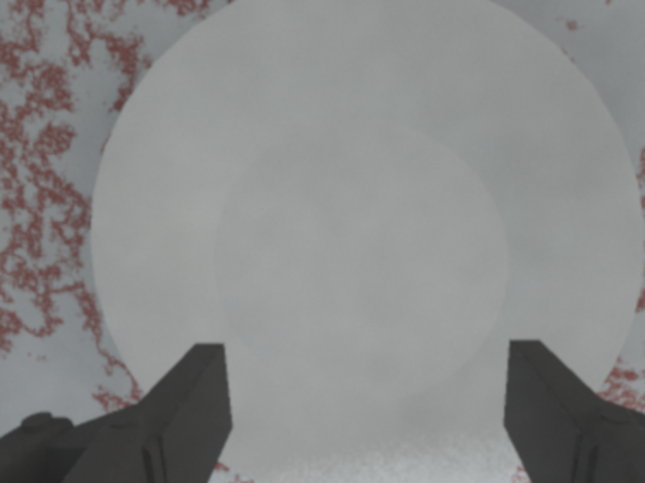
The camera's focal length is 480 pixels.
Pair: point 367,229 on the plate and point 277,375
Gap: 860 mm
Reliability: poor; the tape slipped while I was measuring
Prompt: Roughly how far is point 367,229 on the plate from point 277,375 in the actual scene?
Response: 81 mm.

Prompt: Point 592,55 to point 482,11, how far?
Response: 49 mm.

